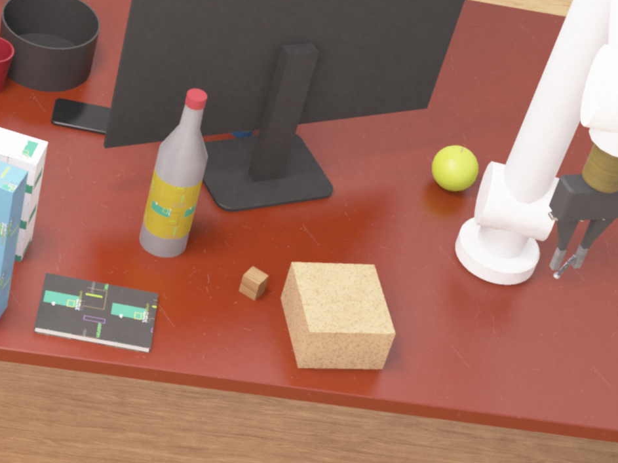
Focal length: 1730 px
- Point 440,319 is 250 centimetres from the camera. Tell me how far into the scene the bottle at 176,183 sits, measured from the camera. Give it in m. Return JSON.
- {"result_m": 2.37}
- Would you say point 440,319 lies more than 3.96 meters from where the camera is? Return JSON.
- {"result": false}
